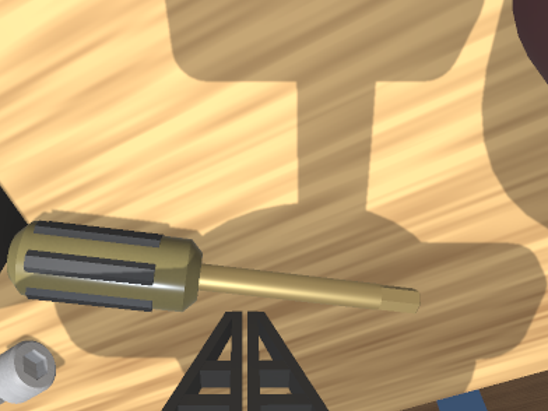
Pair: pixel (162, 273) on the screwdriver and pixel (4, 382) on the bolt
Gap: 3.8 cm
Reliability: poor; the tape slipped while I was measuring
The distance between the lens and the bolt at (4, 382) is 13.7 cm.
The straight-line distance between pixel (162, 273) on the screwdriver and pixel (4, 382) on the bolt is 6.3 cm.
